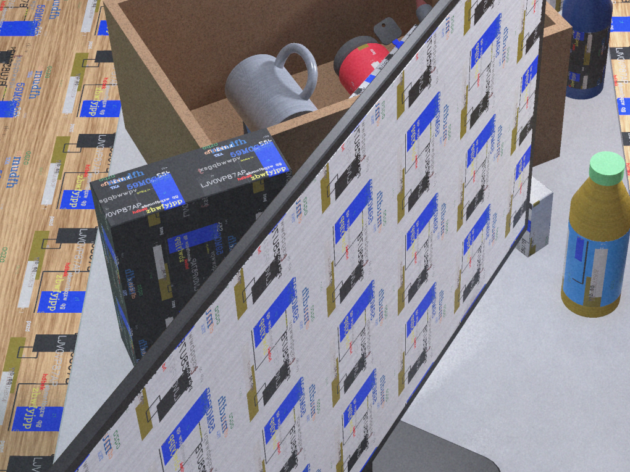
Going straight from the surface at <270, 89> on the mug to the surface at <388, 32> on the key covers 5.6 inches.
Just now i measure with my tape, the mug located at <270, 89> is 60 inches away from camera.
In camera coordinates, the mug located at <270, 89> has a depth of 60 inches.
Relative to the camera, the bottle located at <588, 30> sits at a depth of 62.3 inches.
